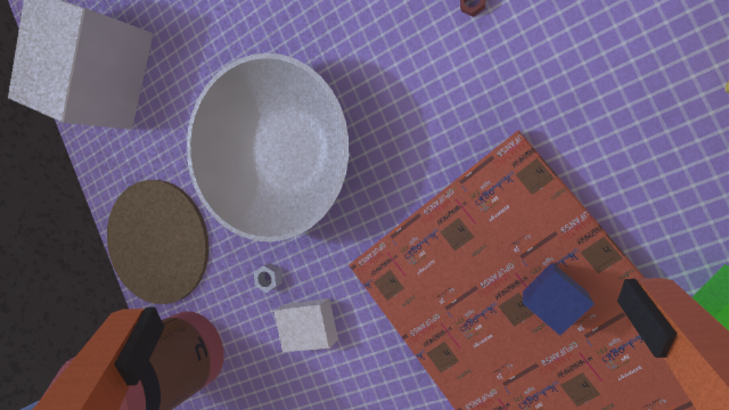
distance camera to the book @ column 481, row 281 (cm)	24
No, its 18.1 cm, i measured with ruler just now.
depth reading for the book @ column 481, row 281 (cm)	18.1
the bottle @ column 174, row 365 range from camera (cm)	20.6
